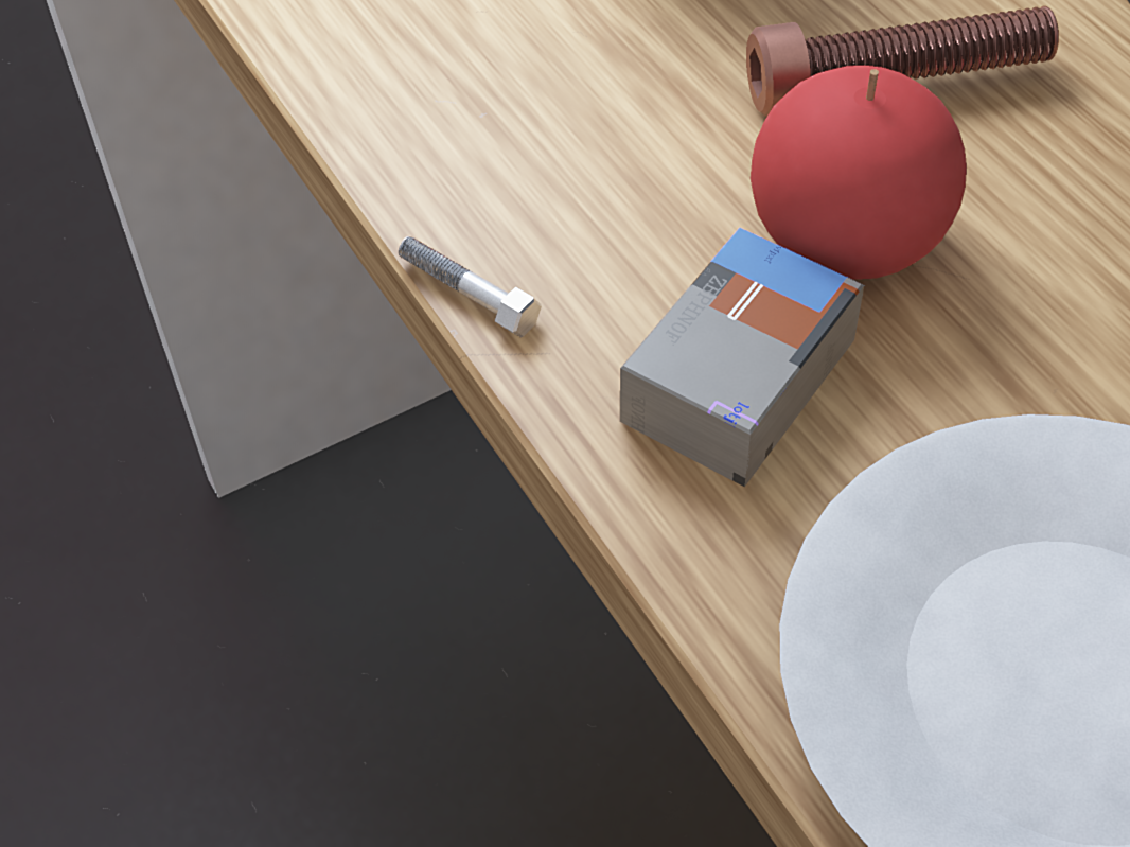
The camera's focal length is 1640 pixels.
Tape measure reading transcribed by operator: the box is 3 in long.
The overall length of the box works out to 3 in.
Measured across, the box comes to 2 in.
